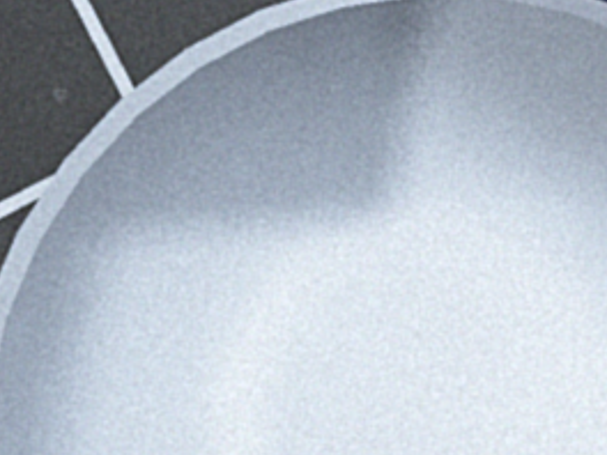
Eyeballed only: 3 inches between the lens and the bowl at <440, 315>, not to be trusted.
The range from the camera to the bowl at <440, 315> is 6 inches.
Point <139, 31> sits 7 inches from the camera.
